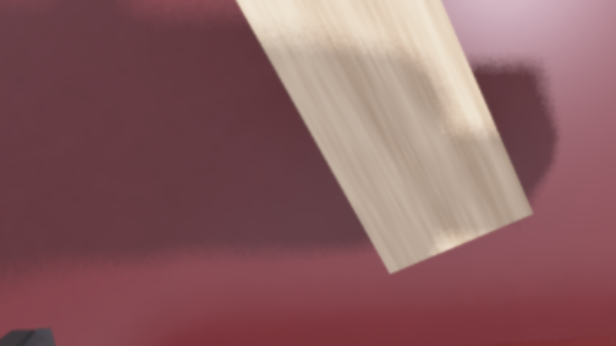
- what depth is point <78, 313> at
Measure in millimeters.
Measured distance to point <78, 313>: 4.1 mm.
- That 4.1 mm doesn't fit this picture. I'd estimate 183 mm.
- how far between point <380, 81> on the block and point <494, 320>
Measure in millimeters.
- Roughly 90 mm
